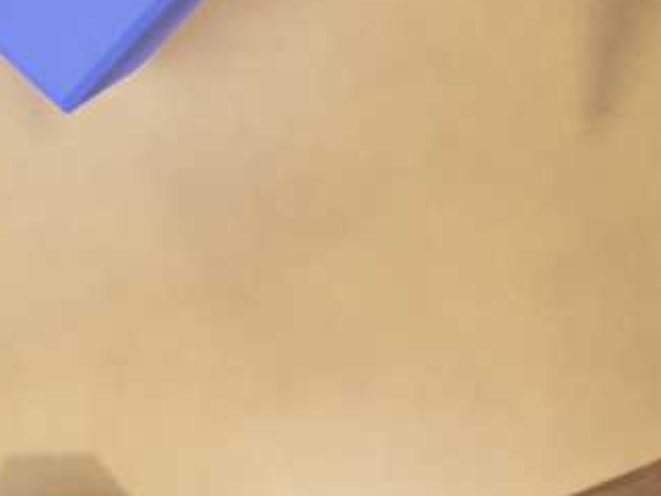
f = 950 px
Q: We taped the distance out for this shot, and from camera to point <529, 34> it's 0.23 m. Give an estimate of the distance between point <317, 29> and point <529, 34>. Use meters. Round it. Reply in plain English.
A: I get 0.05 m.
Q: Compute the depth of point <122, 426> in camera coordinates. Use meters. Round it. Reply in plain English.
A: 0.26 m from the camera.
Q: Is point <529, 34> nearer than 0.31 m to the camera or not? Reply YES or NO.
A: YES
